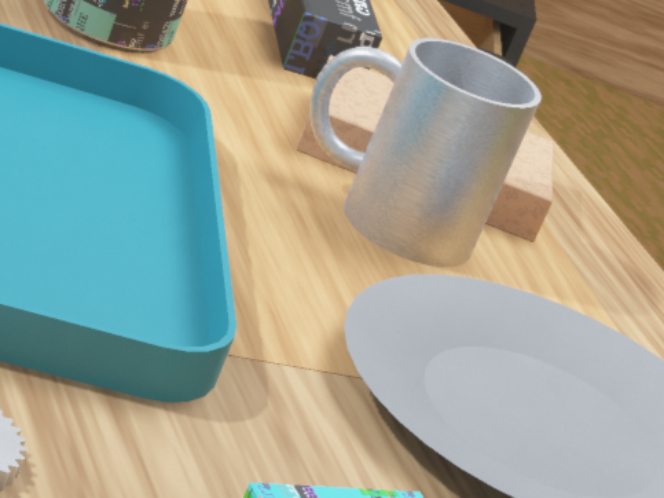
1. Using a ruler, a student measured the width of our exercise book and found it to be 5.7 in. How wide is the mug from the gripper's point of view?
approx. 4.1 in
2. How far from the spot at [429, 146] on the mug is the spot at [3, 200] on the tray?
approx. 8.1 in
